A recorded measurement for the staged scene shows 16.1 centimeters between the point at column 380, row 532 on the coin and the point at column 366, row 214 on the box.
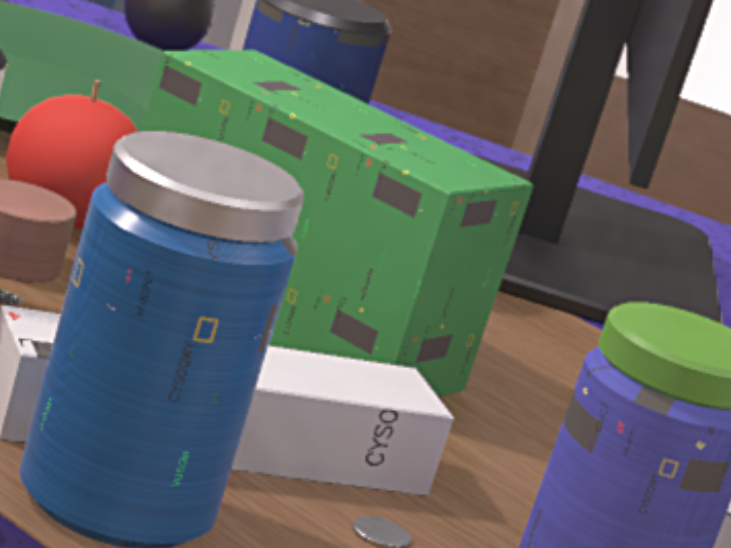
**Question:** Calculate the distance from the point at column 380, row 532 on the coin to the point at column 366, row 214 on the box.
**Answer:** 16.1 centimeters.

